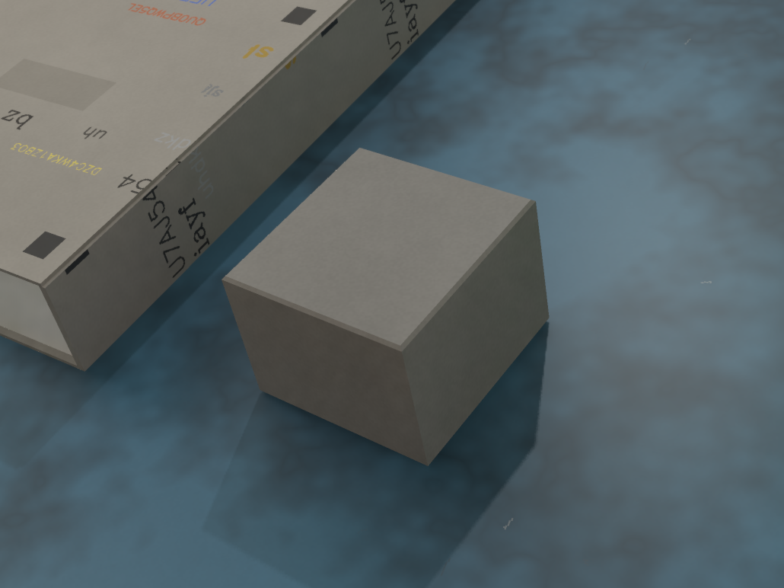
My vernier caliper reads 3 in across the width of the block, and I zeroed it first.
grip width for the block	3 in
